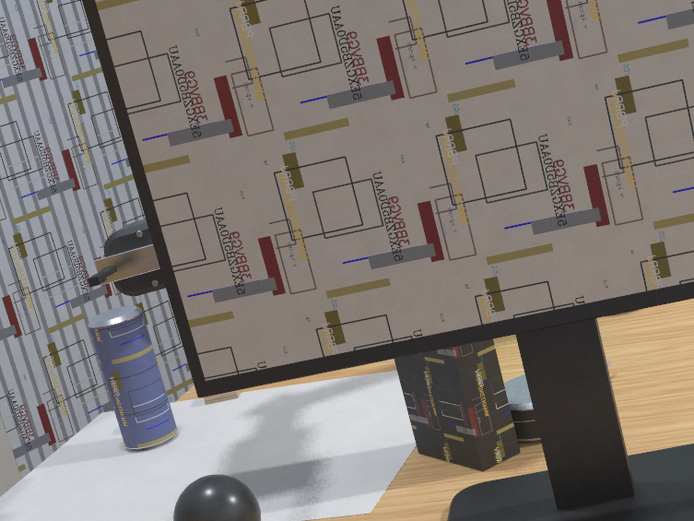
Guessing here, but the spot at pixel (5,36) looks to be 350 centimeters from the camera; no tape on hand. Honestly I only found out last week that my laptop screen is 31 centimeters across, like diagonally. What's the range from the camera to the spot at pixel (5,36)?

approximately 399.6 centimeters

